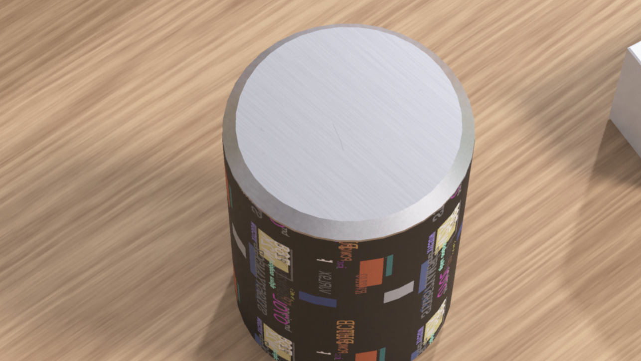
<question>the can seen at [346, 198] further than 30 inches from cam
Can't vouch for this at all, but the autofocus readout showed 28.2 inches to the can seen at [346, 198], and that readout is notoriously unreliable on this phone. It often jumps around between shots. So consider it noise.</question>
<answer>No.</answer>
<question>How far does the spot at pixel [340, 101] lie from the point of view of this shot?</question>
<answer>Roughly 21.3 inches.</answer>
